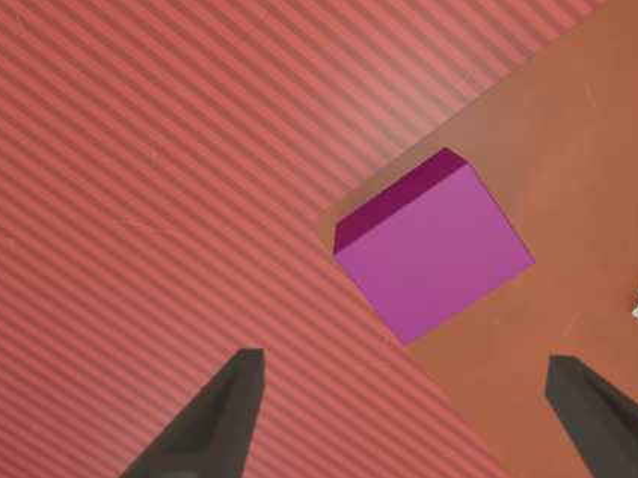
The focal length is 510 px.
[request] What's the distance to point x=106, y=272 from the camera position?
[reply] 29.5 cm
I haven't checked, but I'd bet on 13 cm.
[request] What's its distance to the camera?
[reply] 29.5 cm
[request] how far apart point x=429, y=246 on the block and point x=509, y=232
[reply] 3.5 cm
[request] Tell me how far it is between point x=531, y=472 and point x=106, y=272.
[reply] 28.2 cm
